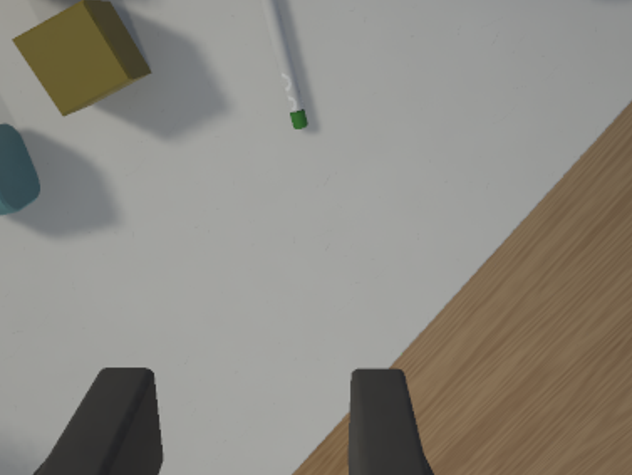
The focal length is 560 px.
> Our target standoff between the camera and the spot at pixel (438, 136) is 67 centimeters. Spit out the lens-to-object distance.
about 32 centimeters
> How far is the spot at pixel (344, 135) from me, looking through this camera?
about 32 centimeters
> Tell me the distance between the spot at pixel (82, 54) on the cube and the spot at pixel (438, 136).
about 19 centimeters
